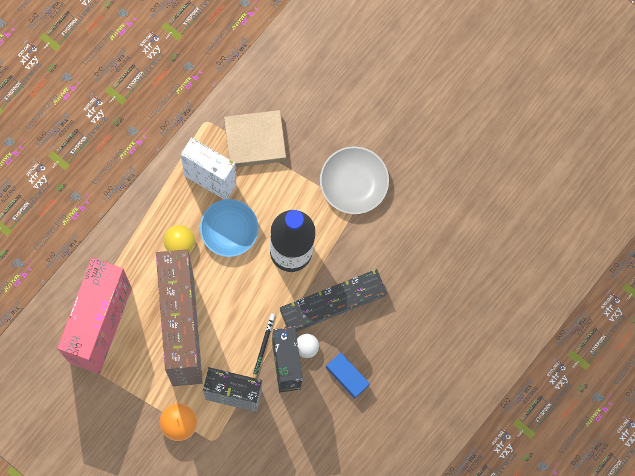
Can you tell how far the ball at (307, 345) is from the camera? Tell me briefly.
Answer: Approximately 3.2 metres.
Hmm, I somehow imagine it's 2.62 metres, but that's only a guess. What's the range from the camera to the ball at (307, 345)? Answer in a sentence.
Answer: The depth is 3.2 metres.
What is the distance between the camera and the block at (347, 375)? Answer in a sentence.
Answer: Its depth is about 3.2 metres.
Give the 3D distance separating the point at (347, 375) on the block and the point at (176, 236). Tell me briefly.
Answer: About 0.39 metres, straight-line.
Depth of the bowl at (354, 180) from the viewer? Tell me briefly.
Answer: 3.3 metres or so.
